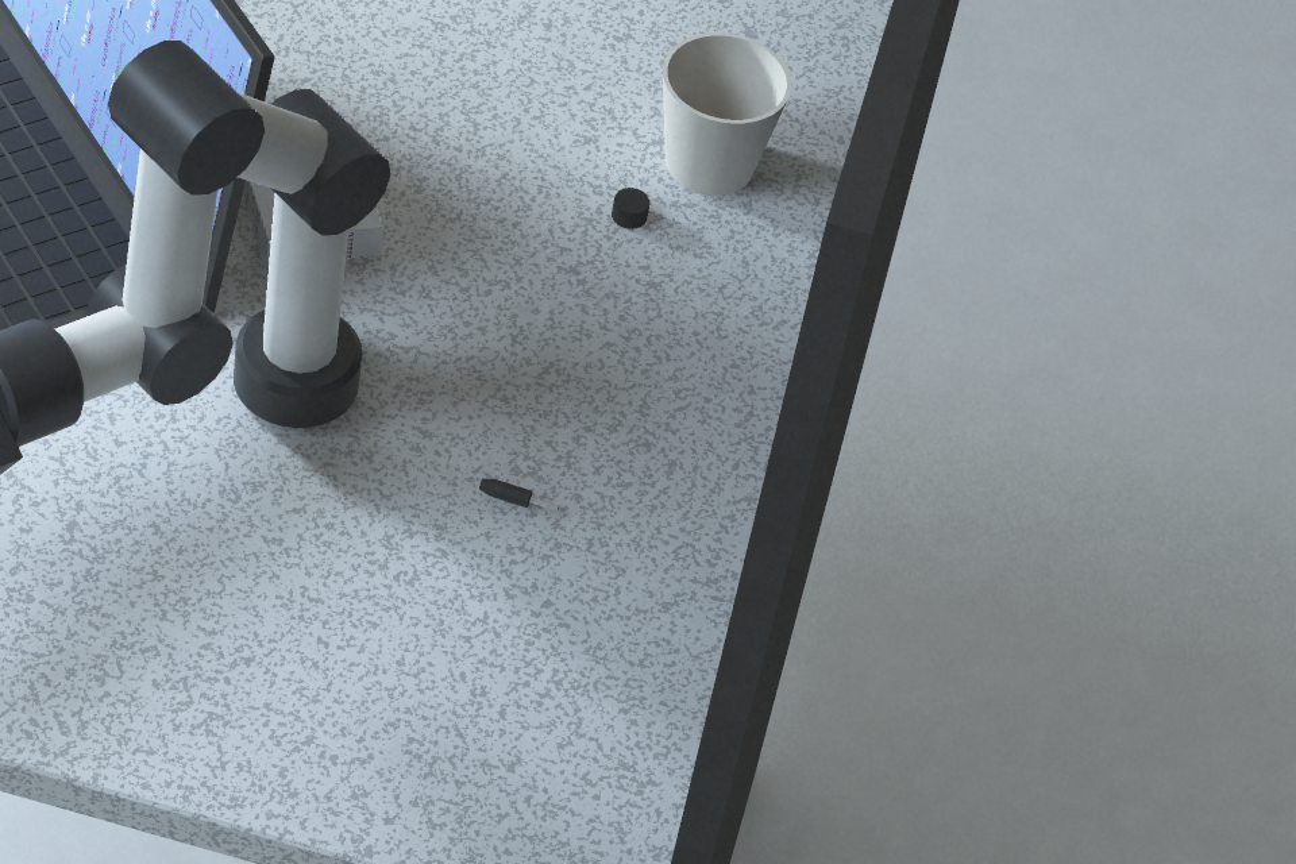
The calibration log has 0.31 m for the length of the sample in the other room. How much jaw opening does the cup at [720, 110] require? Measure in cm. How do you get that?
Distance ≈ 229.3 cm
Edge pixels: (664, 114), (780, 114)
Size in pixels = 780 − 664 = 116 px
Focal length ≈ 3700 px
Actual size = distance × size in pixels / focal length = 229.3 × 116 / 3700 = 7.2 cm
